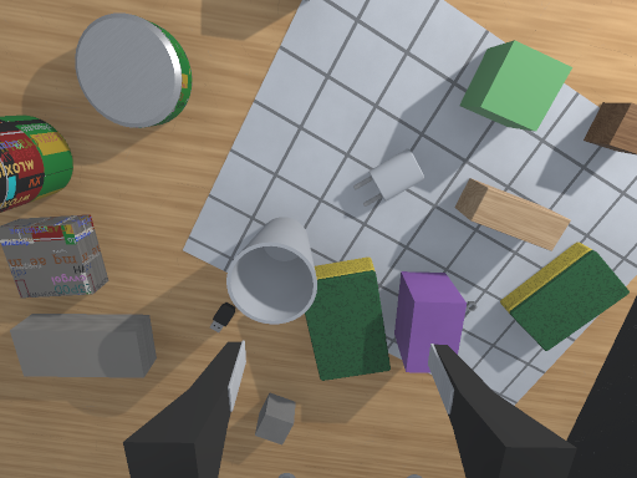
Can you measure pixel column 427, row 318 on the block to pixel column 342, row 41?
25.1 cm
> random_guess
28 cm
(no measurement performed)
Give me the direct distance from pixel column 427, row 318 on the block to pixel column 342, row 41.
25.1 cm
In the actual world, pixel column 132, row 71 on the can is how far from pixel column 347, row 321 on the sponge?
28.5 cm
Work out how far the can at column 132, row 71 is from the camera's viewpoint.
30.7 cm
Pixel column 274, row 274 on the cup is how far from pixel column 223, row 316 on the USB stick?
8.8 cm
